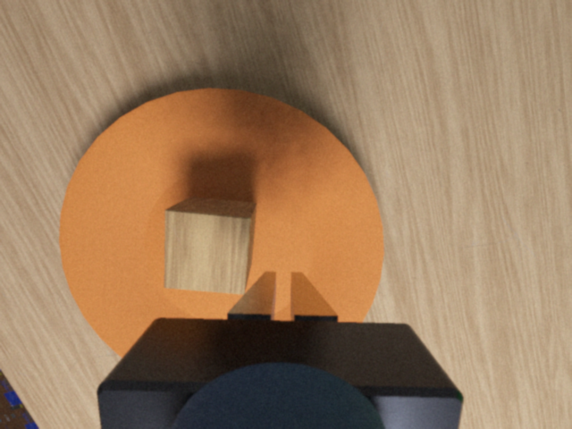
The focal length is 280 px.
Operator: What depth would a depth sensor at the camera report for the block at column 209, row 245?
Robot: around 0.168 m
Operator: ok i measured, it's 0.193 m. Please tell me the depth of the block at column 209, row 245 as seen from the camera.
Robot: 0.193 m
